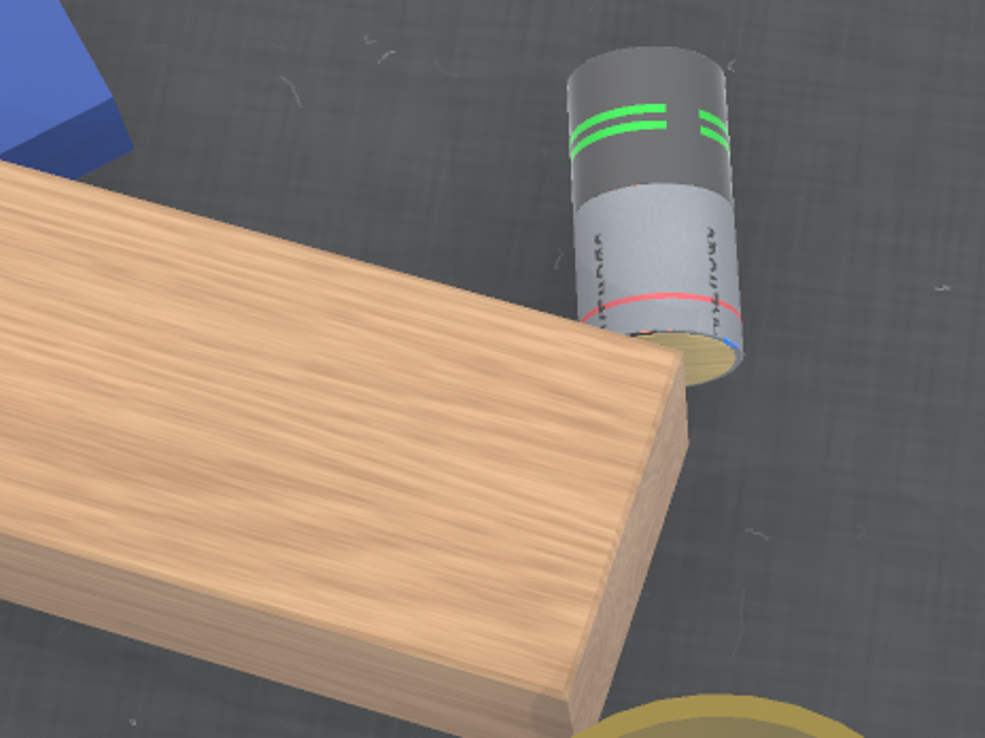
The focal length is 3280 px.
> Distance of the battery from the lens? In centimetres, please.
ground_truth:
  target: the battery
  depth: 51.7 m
51.7 m can't be right. It looks like about 51.7 cm.
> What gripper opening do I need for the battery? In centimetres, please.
2.5 cm
